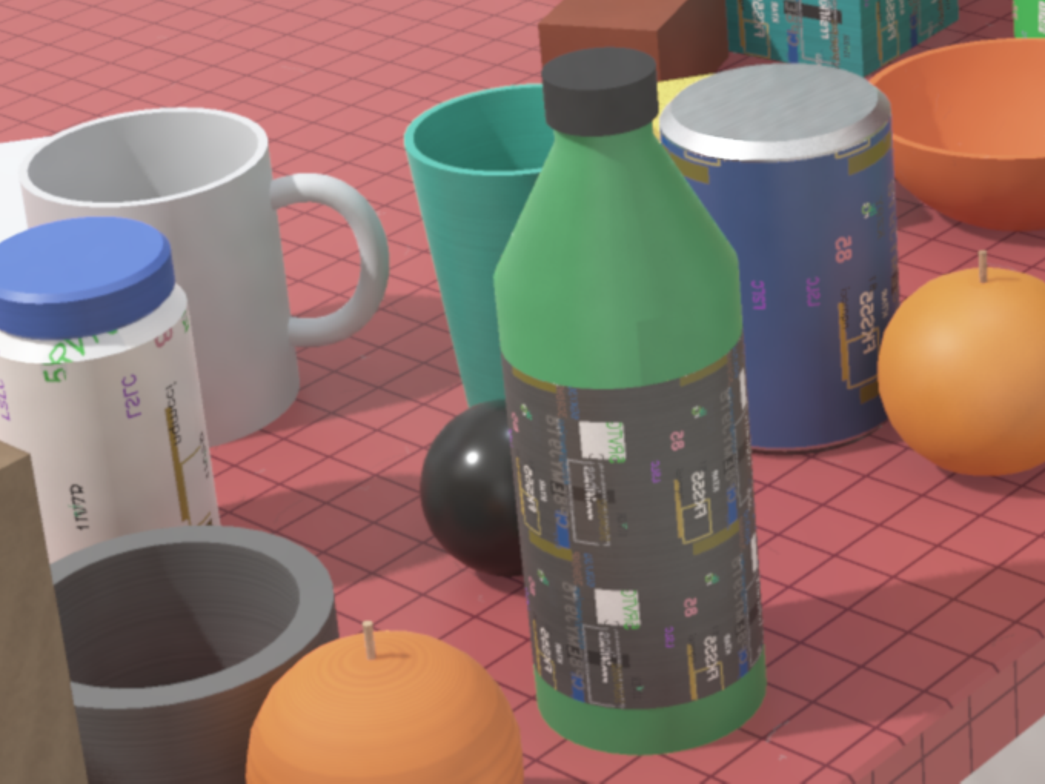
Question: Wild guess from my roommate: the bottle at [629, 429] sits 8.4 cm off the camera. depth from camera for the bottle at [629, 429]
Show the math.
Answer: Physical span ~ 6.4 cm
Edge pixels: (508, 409), (745, 392)
Span in the image = sqrt((745 - 508)**2 + (409 - 392)**2) = 238 px
Focal length ~ 3080 px
Distance = focal length * physical span / span in the image = 3080 * 6.4 / 238 = 82.8 cm
